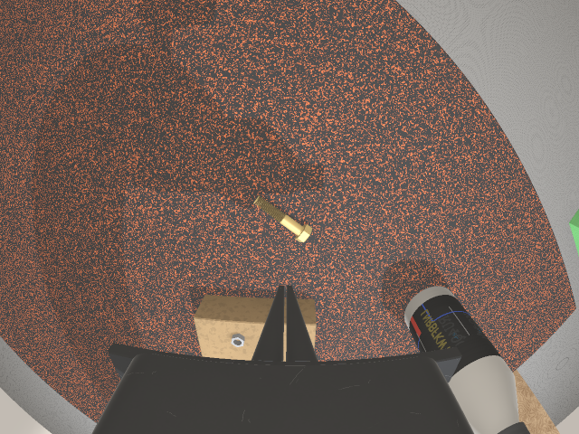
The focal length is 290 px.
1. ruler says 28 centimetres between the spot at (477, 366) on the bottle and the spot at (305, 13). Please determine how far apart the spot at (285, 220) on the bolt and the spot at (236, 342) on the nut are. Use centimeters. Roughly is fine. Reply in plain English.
11 centimetres
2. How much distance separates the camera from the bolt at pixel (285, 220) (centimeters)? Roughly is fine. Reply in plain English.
It's 22 centimetres away.
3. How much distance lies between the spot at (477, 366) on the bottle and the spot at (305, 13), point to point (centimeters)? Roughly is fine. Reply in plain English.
Straight line: 28 centimetres.
